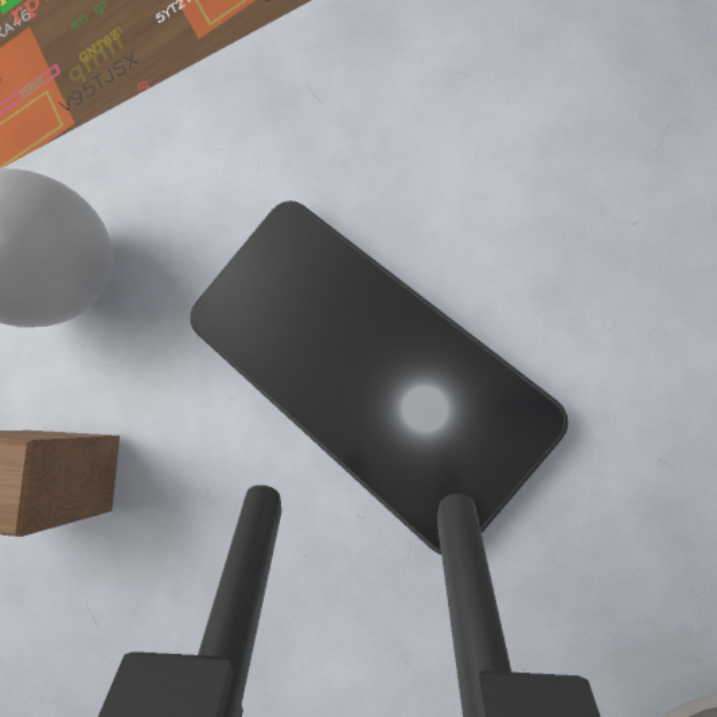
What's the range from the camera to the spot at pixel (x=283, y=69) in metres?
0.228
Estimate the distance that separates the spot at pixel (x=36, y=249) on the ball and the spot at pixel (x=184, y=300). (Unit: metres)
0.062
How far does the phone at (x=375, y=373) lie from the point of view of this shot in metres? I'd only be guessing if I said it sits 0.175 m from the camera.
0.192
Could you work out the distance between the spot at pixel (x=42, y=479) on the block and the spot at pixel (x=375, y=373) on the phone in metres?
0.135
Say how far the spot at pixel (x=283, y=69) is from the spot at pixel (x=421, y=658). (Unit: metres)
0.273
